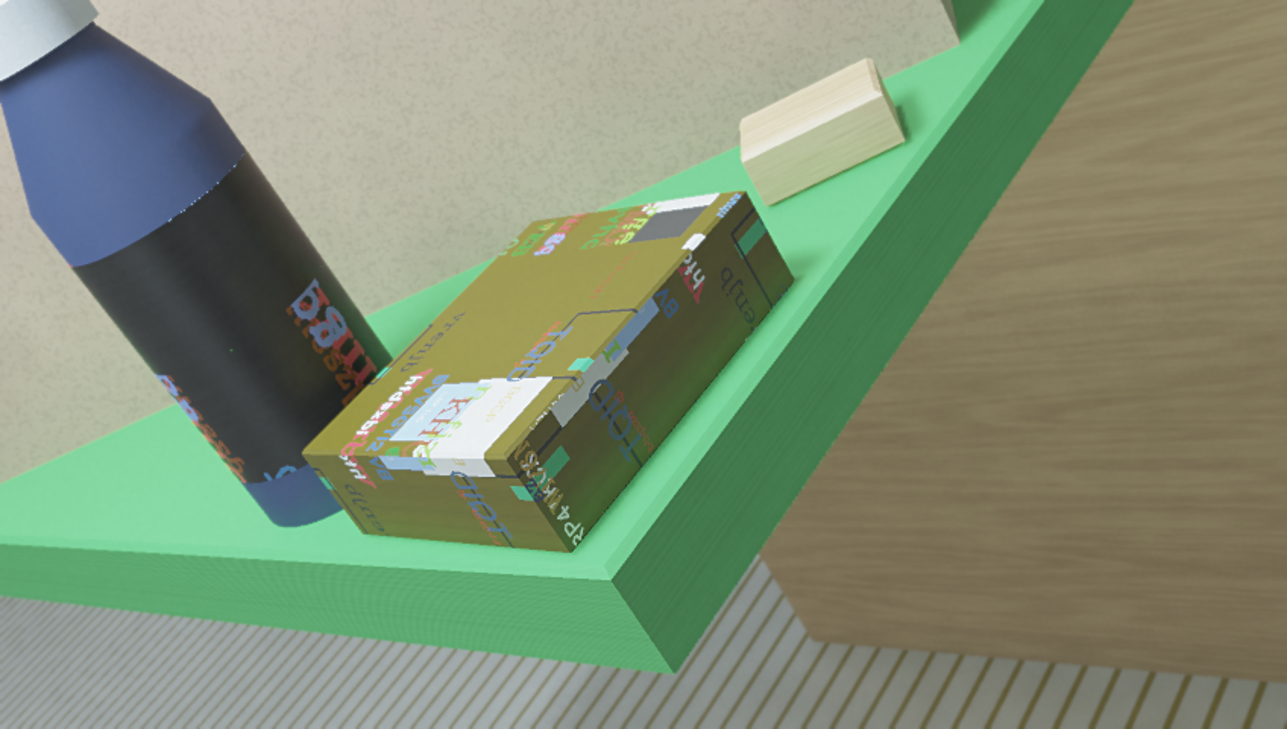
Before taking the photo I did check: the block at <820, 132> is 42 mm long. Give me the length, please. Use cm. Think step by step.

Actual size = 4.2 cm (your figure)
No estimate is needed, so the answer is 4.2 cm.
